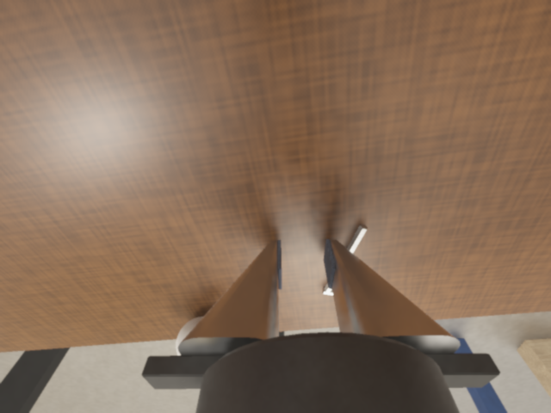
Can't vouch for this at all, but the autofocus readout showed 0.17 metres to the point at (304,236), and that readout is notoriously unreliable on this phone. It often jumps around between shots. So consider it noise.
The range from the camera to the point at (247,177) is 0.1 metres.
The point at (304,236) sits 0.12 metres from the camera.
